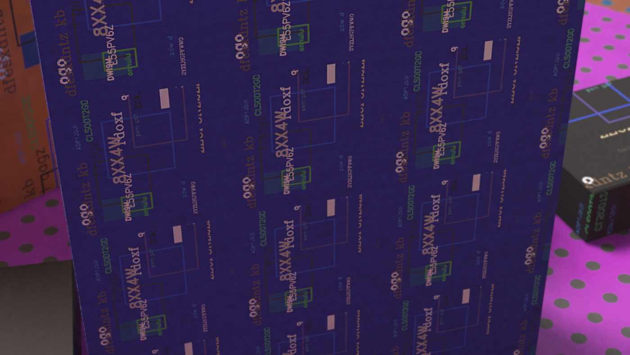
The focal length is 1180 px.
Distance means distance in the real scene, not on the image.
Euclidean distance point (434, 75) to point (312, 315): 10 cm
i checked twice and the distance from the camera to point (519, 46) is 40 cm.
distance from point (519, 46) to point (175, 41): 12 cm
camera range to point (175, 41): 36 cm
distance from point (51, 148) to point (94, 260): 21 cm
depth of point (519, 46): 40 cm
